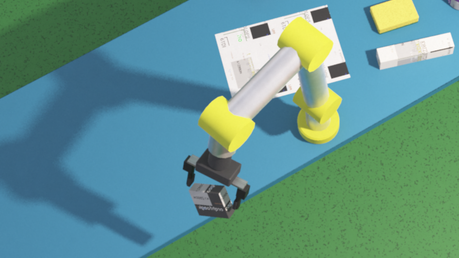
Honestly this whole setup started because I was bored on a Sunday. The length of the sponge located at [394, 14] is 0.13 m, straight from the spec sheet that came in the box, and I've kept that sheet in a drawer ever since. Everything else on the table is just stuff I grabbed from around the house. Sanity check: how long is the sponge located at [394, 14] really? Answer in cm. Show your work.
Physical size = 13.0 cm (from the question)
No estimate is needed, so the answer is 13.0 cm.
